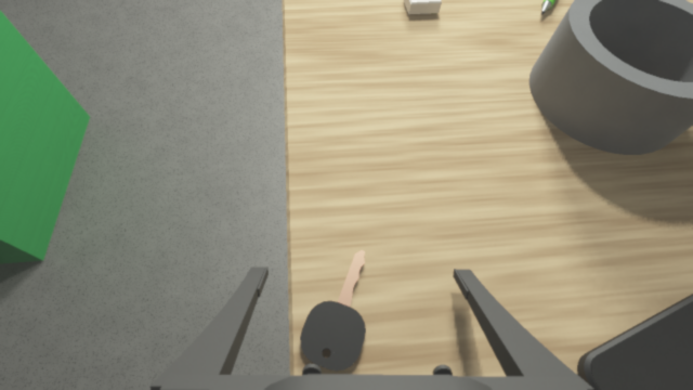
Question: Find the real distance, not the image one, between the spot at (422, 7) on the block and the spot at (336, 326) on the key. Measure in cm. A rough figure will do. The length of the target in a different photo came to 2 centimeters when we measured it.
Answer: About 24 centimeters, straight-line.

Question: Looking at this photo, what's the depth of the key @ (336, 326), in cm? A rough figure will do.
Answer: The depth is 16 centimeters.

